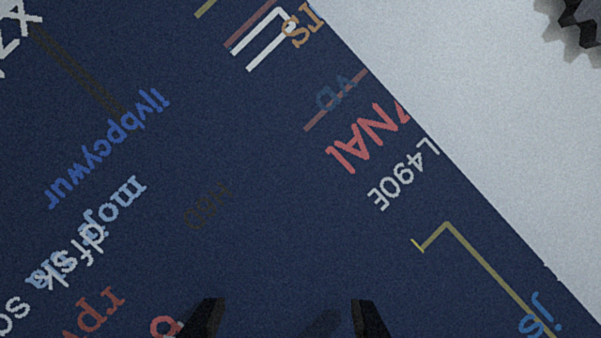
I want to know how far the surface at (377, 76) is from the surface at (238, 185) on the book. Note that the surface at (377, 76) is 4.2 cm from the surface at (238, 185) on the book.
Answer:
4.2 cm
